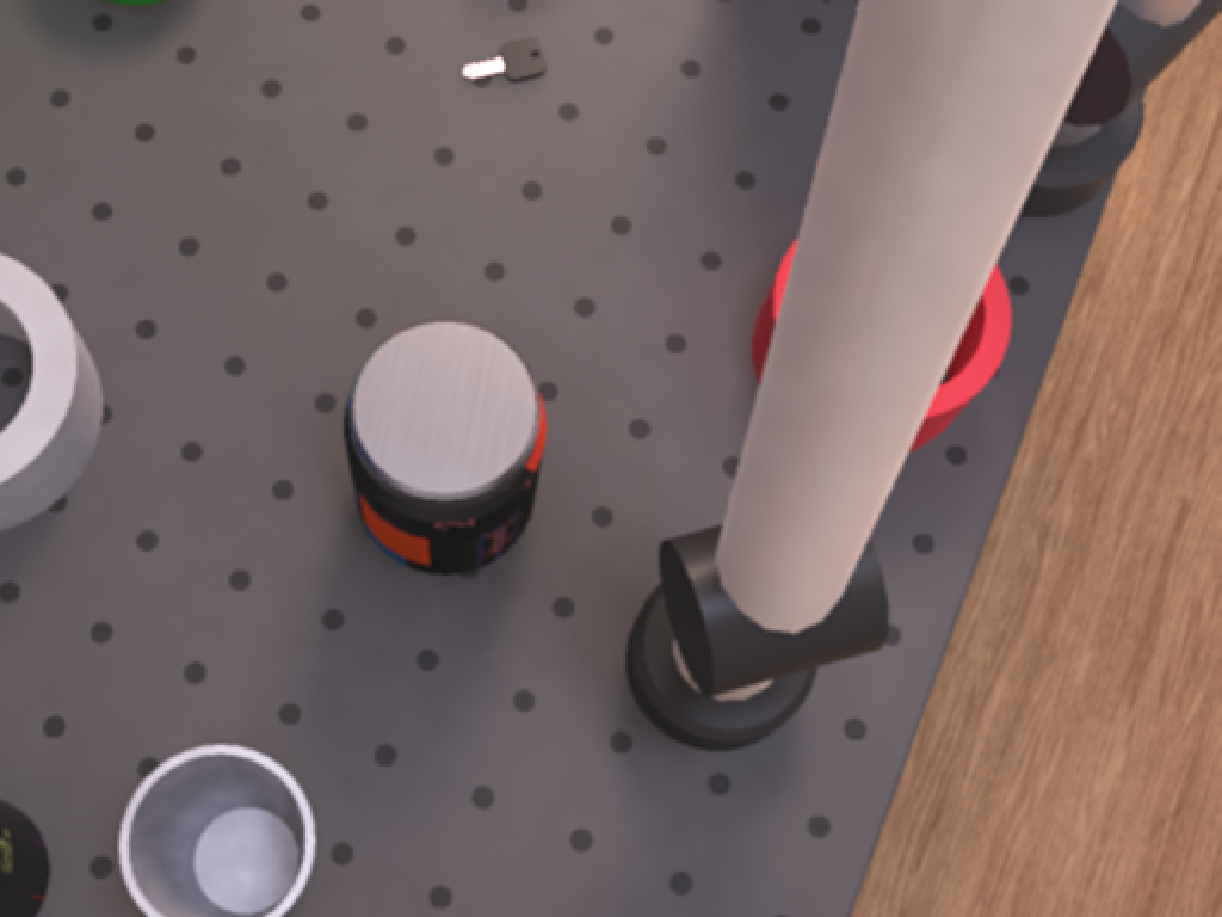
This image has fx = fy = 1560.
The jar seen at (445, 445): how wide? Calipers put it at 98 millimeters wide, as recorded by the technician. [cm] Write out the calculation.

Actual size: about 9.8 cm (your figure)
There's nothing to calculate: the width is 9.8 cm.
